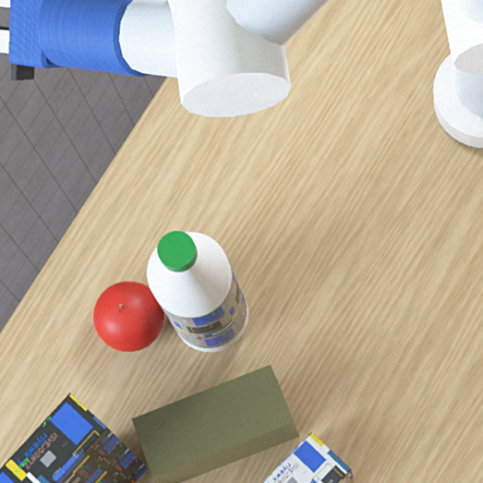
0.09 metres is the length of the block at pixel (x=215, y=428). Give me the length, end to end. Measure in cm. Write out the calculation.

Real size ≈ 9.0 cm (given)
So the length is 9.0 cm.
